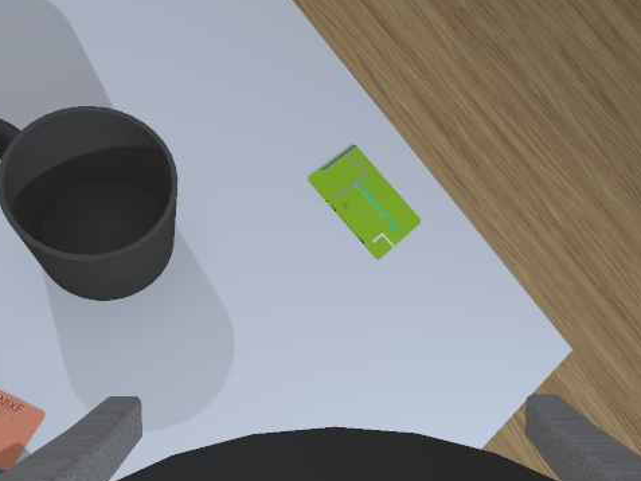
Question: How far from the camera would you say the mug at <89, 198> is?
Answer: The mug at <89, 198> sits about 412 mm away.

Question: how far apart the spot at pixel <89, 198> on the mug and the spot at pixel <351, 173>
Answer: Estimated: 197 mm.

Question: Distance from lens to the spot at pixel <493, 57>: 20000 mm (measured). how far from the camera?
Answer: 20000 mm can't be right. It looks like about 1441 mm.

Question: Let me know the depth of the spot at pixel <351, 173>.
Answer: Maybe 473 mm.

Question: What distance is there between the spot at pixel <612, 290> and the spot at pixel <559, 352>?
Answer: It comes to 977 mm.

